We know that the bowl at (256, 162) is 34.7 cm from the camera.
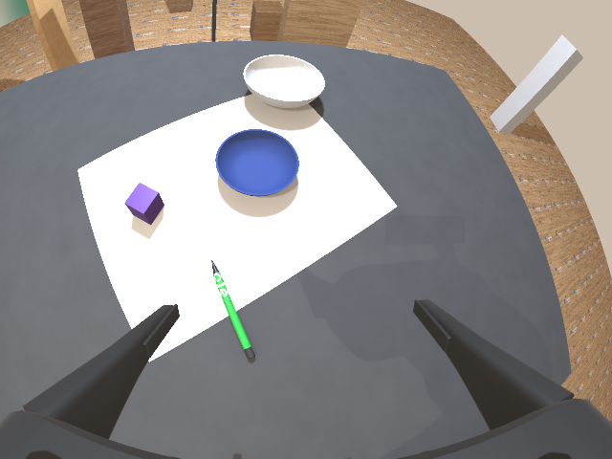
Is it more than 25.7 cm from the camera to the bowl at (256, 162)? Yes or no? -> yes
